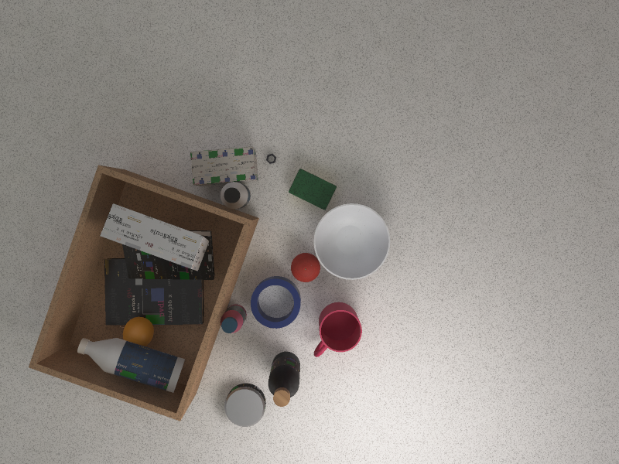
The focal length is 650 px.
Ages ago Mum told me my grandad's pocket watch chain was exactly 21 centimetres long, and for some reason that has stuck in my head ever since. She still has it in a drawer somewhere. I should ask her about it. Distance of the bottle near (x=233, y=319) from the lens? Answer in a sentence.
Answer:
The depth of the bottle near (x=233, y=319) is 125.2 centimetres.
